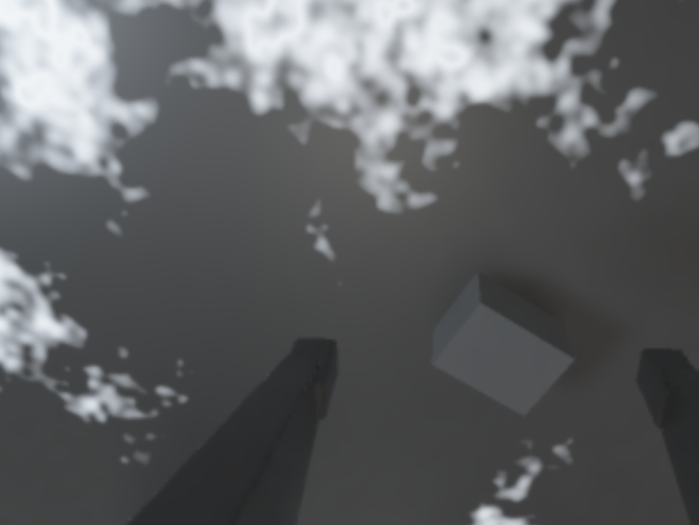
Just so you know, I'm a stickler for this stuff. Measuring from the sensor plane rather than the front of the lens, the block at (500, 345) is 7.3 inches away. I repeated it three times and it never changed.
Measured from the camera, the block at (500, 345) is 7.3 inches away.
